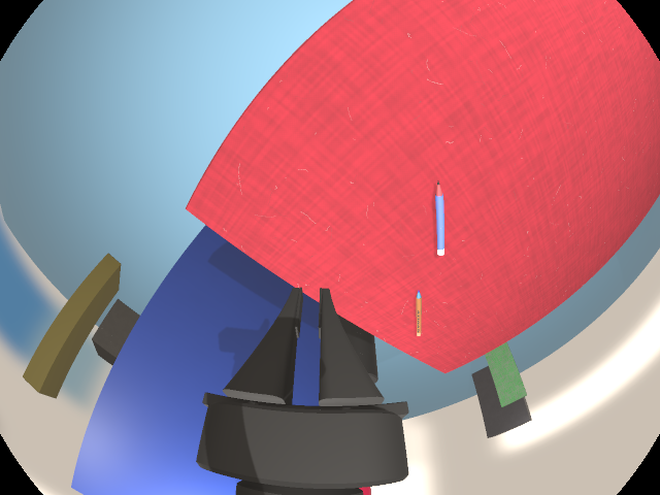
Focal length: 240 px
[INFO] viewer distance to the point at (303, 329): 70.1 centimeters
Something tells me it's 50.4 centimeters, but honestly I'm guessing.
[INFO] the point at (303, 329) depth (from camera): 70.1 centimeters
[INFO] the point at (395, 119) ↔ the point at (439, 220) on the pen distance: 10.6 centimeters
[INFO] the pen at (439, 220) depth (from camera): 21.5 centimeters
